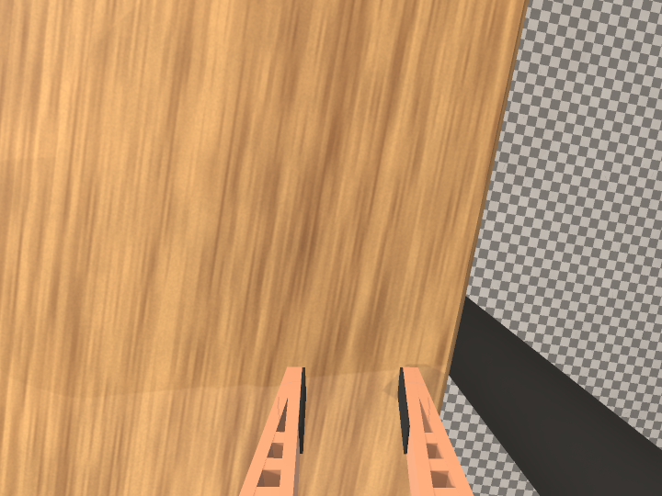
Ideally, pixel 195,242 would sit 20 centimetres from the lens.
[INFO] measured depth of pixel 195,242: 17 centimetres
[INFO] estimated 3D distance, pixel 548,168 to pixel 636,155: 16 centimetres
